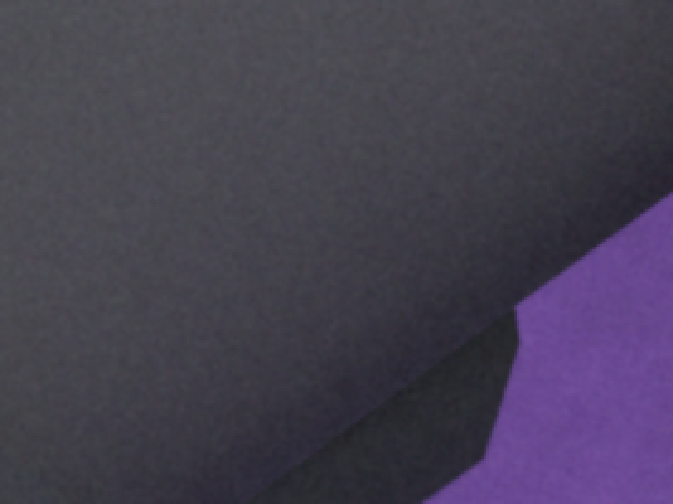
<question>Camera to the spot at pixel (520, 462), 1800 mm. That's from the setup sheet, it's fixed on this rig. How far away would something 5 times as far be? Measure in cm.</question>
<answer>900 cm</answer>
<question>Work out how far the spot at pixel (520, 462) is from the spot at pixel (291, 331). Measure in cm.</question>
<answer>approx. 135.6 cm</answer>
